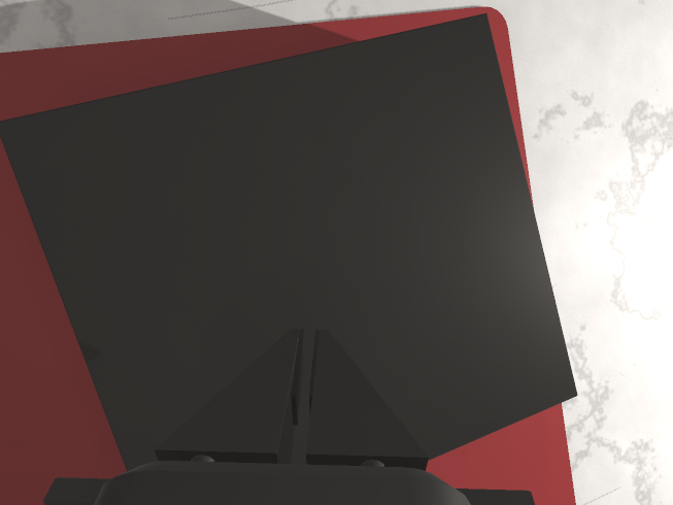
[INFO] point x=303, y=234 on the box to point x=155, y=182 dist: 5.6 centimetres
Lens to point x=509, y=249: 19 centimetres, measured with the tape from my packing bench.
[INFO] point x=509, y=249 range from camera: 19 centimetres
